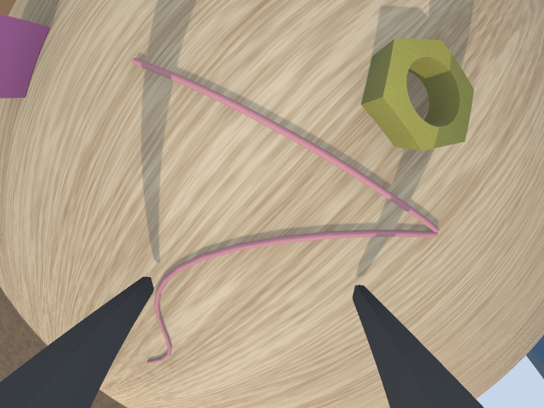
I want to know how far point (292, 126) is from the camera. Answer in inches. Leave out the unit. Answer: 3
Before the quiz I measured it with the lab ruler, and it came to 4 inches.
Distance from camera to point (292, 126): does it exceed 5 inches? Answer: no
